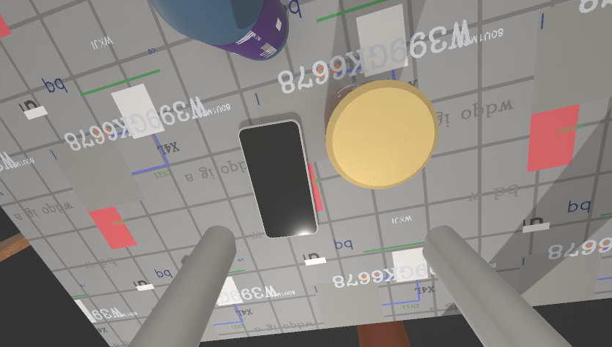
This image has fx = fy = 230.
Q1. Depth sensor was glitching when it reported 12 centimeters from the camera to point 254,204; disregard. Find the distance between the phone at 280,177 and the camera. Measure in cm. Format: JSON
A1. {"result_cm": 27.3}

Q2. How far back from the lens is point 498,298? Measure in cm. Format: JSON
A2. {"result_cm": 6.5}

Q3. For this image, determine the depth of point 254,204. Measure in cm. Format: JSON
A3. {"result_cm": 29.7}

